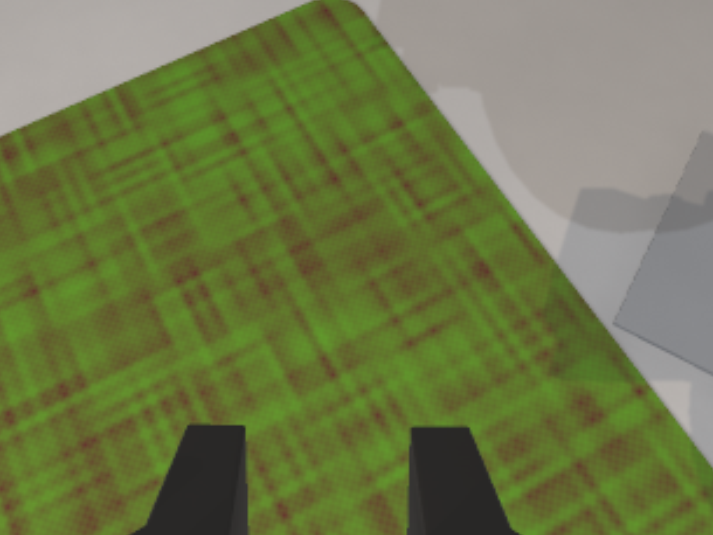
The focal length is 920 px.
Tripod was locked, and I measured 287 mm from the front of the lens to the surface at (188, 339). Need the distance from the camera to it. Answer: The distance from the camera to the surface at (188, 339) is 287 mm.
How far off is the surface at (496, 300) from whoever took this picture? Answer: The distance between the lens and the surface at (496, 300) is 293 mm.
